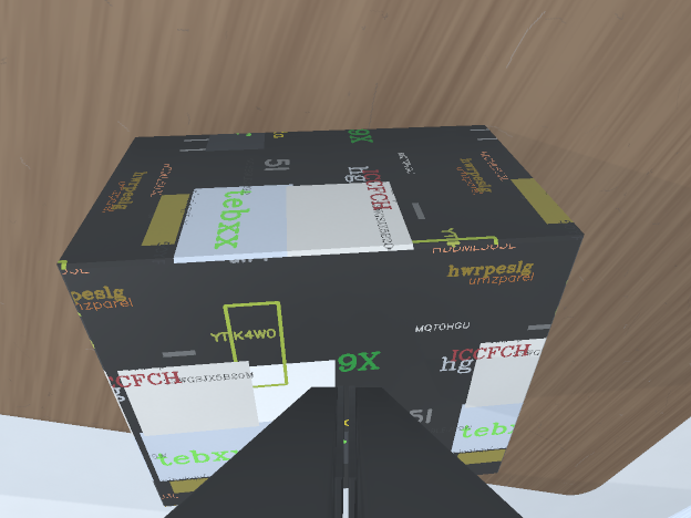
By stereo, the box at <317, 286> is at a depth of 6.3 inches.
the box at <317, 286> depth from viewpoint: 6.3 inches
